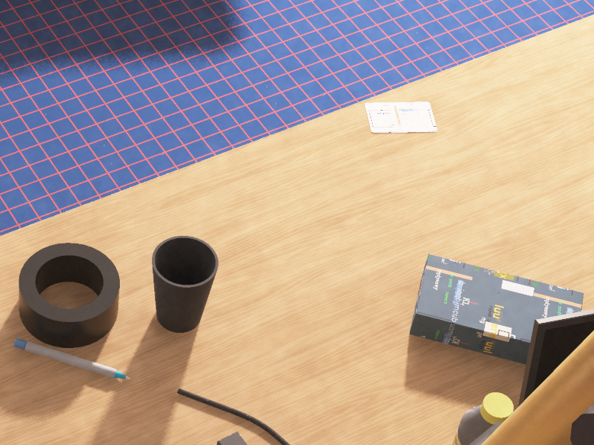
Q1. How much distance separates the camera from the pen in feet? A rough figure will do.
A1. 6

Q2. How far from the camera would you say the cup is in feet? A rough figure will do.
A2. 6

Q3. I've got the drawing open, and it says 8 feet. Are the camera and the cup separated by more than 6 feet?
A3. Yep

